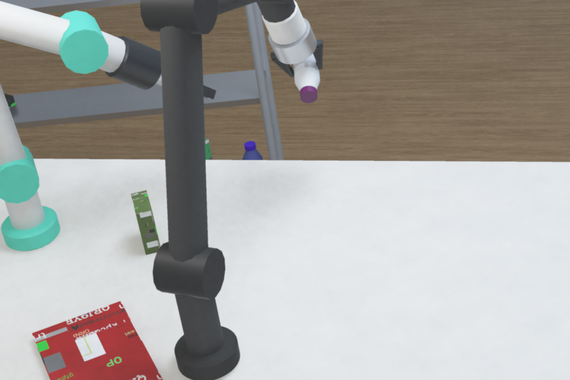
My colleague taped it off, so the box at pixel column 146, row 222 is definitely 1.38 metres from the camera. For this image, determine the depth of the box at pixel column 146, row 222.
1.38 metres.

